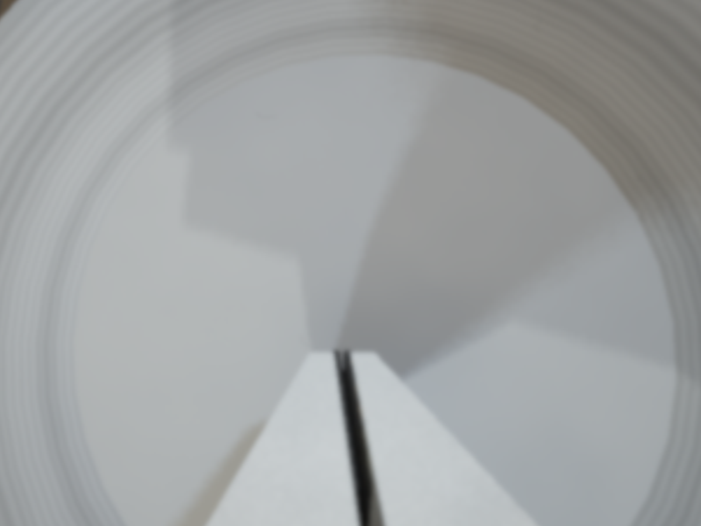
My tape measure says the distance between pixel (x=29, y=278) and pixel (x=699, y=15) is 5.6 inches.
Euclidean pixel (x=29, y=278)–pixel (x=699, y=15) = 5.6 inches
